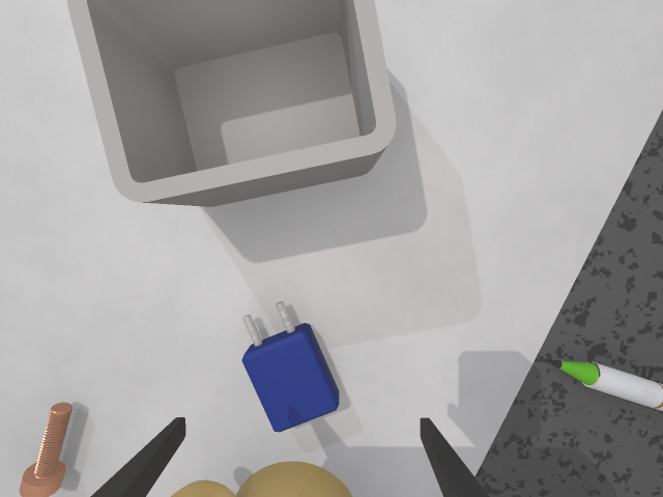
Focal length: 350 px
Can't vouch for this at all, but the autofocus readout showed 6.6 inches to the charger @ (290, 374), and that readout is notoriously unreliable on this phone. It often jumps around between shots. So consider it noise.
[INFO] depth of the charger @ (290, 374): 6.9 inches
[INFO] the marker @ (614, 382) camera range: 7 inches
